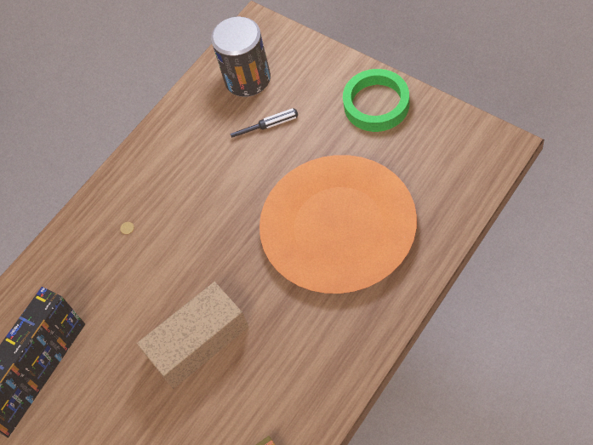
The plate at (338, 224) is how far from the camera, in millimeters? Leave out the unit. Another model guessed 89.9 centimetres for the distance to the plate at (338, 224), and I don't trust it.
1297
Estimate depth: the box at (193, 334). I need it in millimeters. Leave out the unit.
1192
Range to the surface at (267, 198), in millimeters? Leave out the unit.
1318
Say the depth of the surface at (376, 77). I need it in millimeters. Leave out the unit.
1397
